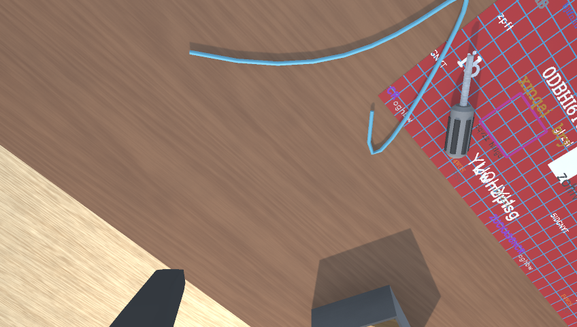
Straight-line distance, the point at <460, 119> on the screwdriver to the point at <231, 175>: 207 mm.
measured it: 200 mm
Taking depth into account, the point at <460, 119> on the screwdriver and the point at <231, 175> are 200 mm apart.
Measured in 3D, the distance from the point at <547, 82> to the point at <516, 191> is 97 mm.
